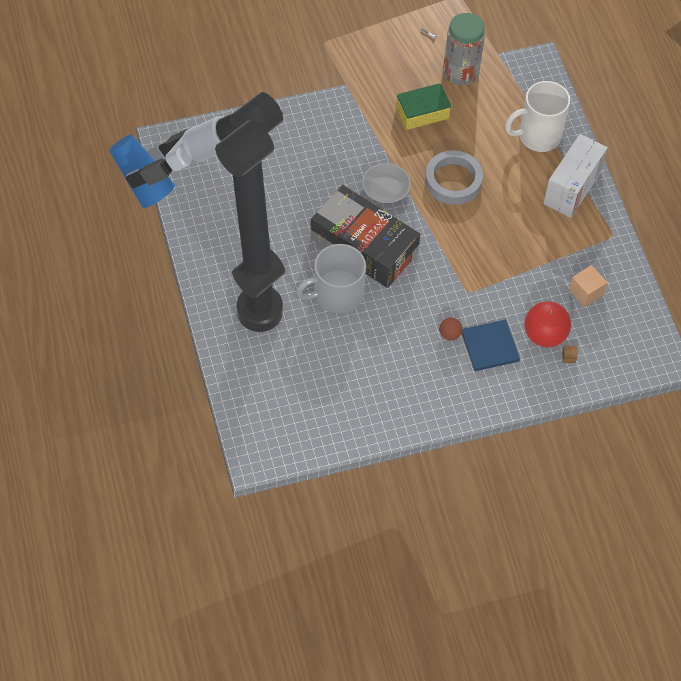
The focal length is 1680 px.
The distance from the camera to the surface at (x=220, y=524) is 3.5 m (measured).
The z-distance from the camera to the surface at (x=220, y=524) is 3.5 m.
